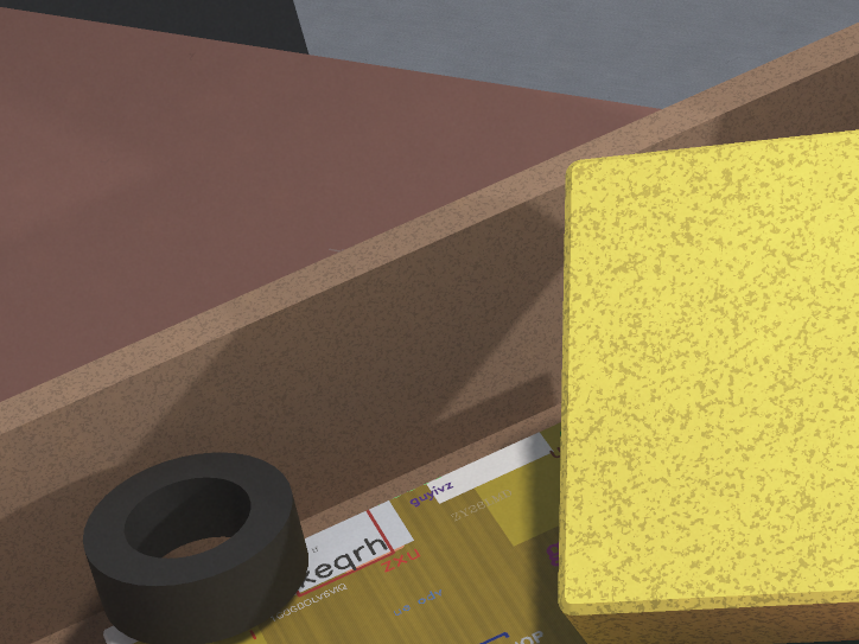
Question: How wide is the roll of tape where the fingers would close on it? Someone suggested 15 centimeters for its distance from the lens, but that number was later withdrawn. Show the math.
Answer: Depth ≈ 61.7 cm
Endpoints: (93, 579), (297, 520)
Span in the image = √((297 − 93)² + (579 − 520)²) = 212 px
Focal length ≈ 2550 px
Real span = depth × span in the image ÷ focal length = 61.7 × 212 ÷ 2550 = 5.1 cm
